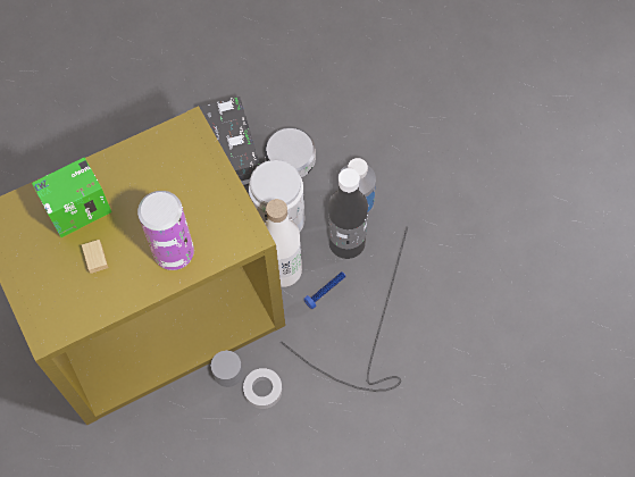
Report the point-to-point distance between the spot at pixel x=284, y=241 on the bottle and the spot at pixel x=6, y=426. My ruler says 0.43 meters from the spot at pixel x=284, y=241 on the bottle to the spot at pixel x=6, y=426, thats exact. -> 0.43 meters.
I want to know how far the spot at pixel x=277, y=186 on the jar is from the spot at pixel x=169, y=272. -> Around 0.26 meters.
